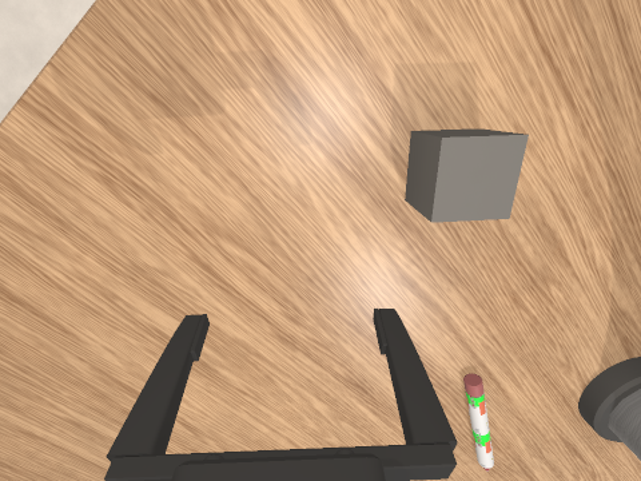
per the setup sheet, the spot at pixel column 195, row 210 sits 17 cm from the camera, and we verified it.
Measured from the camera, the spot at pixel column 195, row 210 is 17 cm away.
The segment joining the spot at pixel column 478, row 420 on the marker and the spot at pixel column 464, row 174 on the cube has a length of 20.3 cm.
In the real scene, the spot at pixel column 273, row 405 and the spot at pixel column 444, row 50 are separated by 24.7 cm, point to point.
